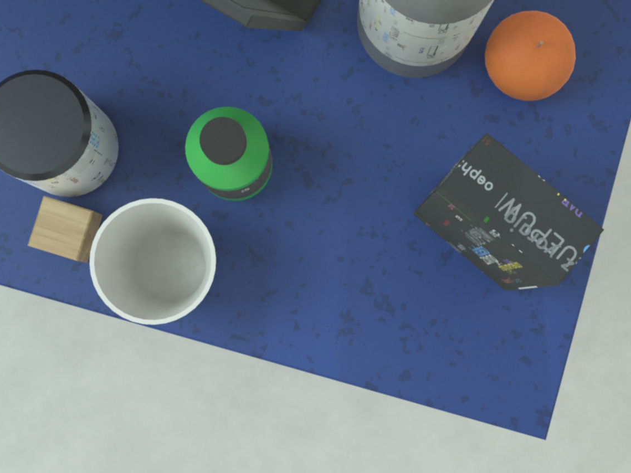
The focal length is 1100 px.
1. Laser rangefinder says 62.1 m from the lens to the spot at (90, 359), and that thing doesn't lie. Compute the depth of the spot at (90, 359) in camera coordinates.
I think there's been a mix-up: it looks like 62.1in, not 62.1 m.
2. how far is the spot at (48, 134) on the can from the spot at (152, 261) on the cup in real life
5.6in
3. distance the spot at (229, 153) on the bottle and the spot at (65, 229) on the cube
6in
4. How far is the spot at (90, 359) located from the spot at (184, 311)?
35.2in
